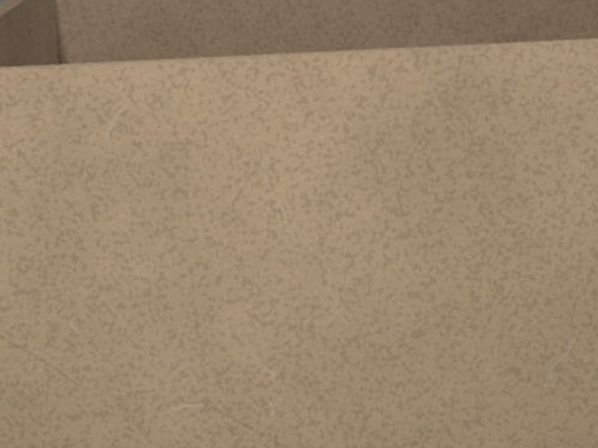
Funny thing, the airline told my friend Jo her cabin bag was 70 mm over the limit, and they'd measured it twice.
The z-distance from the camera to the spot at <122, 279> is 543 mm.
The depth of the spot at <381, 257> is 542 mm.
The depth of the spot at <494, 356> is 546 mm.
